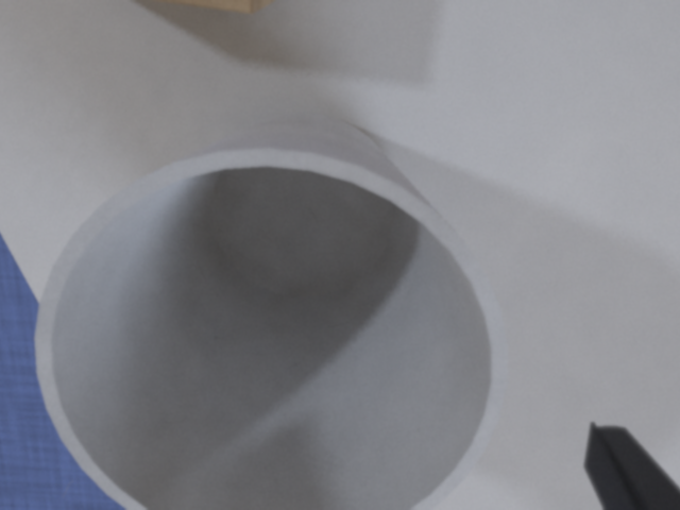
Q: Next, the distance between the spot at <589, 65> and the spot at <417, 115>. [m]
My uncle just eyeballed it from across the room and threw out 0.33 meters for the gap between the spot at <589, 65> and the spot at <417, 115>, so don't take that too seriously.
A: 0.05
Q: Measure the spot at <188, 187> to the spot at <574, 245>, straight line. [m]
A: 0.12
